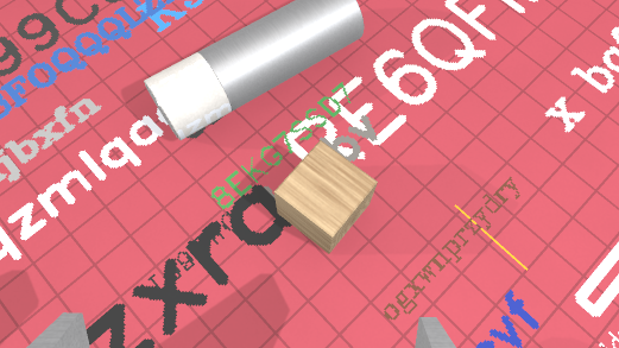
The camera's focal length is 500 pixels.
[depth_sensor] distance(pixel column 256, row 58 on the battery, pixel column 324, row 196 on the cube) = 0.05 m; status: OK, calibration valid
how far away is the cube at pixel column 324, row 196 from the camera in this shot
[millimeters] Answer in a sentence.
Along the camera's viewing axis, the cube at pixel column 324, row 196 is 138 millimeters out.

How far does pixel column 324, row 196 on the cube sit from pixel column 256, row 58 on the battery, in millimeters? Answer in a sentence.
The distance from pixel column 256, row 58 on the battery to pixel column 324, row 196 on the cube is 50 millimeters.

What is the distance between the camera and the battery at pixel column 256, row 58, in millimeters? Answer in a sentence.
The z-distance from the camera to the battery at pixel column 256, row 58 is 155 millimeters.

